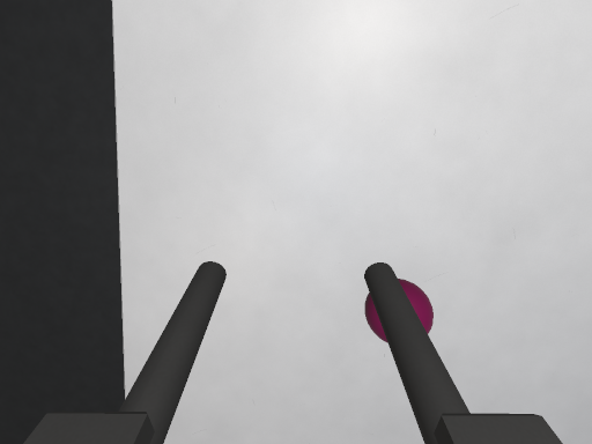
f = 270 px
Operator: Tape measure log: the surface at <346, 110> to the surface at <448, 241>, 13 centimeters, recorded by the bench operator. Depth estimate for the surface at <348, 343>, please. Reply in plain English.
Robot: Depth: 23.6 centimeters.
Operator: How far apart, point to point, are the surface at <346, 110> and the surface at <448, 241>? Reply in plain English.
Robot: I get 13 centimeters.
